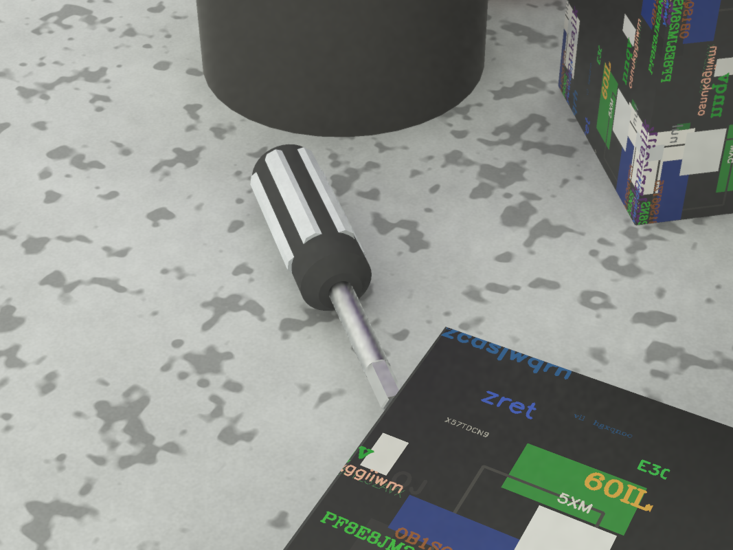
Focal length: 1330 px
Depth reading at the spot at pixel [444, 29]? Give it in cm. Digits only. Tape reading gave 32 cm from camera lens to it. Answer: 32
